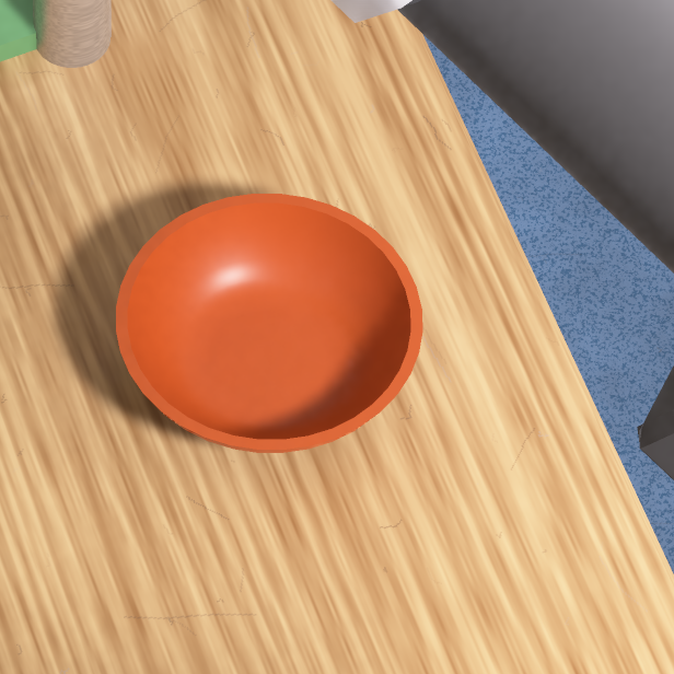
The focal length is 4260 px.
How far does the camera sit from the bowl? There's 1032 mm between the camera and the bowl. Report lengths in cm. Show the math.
Distance = 103.2 cm, as given
Answer: 103.2 cm
